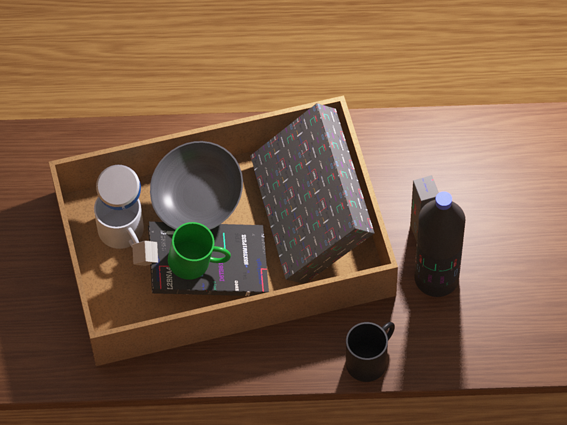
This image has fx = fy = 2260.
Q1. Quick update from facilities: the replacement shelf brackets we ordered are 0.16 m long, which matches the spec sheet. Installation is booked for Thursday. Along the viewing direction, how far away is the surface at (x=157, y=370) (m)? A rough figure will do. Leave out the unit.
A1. 4.3

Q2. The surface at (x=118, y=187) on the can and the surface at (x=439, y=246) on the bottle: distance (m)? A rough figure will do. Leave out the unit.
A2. 0.6

